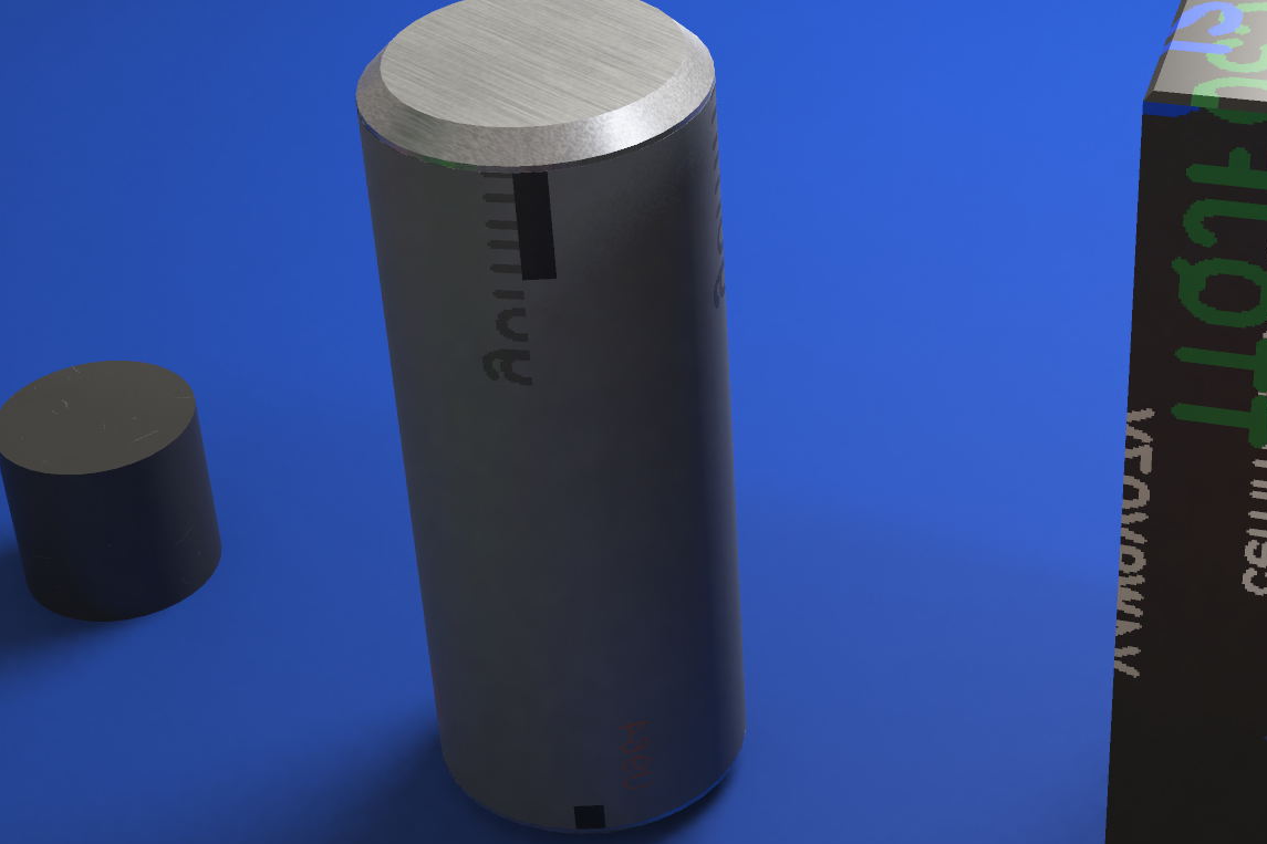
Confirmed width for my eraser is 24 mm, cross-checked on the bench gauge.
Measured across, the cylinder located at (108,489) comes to 37 mm.
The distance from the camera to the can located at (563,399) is 404 mm.
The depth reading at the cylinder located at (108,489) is 498 mm.
